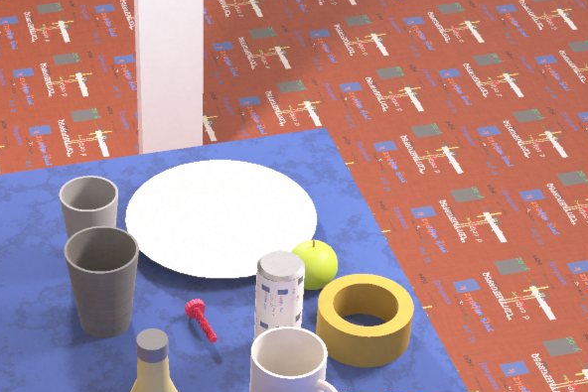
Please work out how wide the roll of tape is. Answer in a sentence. Measured across, the roll of tape comes to 11 centimetres.
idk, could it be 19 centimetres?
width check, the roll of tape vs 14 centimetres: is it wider no
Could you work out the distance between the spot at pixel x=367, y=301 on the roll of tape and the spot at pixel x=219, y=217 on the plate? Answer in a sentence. The Euclidean distance from the spot at pixel x=367, y=301 on the roll of tape to the spot at pixel x=219, y=217 on the plate measures 25 centimetres.
